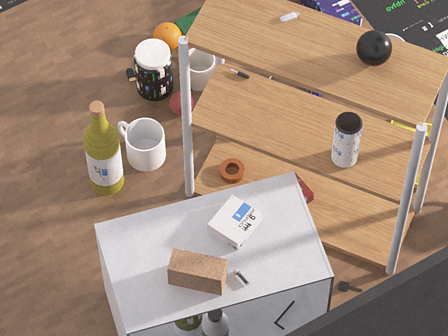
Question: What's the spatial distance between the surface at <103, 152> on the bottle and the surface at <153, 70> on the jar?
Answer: Approximately 0.28m.

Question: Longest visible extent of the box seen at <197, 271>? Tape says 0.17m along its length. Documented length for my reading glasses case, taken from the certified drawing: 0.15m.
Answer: 0.17m.

